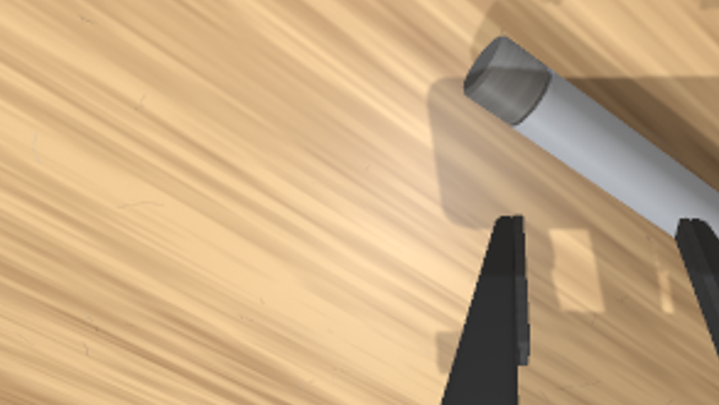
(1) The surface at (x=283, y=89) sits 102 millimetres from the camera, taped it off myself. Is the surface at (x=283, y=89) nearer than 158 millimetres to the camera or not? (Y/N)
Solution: Y
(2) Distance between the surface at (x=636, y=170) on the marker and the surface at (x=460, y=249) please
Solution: 41 millimetres
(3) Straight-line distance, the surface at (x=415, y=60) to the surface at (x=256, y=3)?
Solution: 25 millimetres
